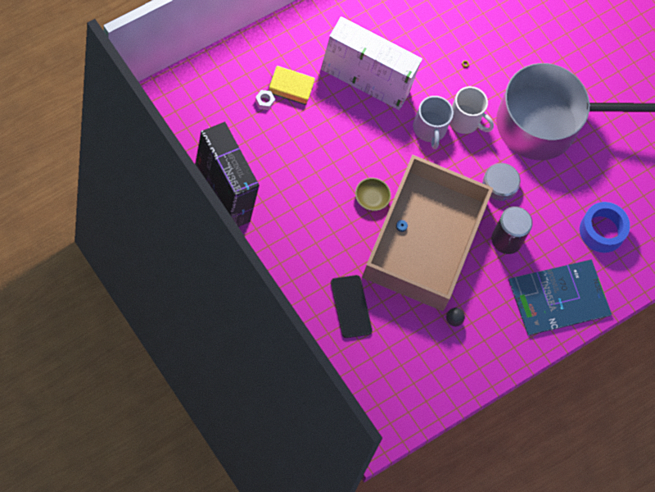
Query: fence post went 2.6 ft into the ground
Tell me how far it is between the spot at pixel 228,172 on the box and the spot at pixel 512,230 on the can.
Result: 2.2 ft
